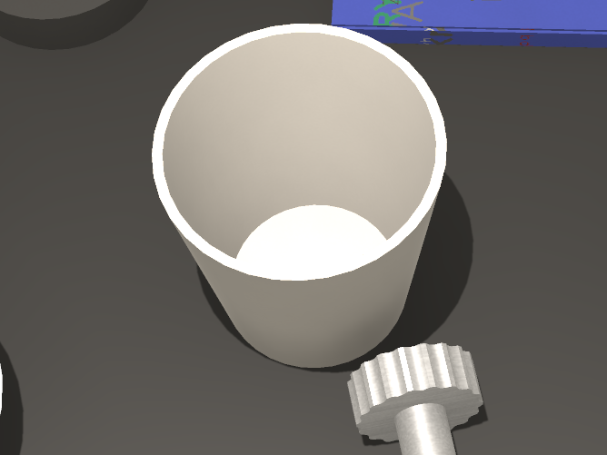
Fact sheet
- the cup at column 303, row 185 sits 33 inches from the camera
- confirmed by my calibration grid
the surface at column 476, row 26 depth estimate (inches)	34.4
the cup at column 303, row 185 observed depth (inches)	33
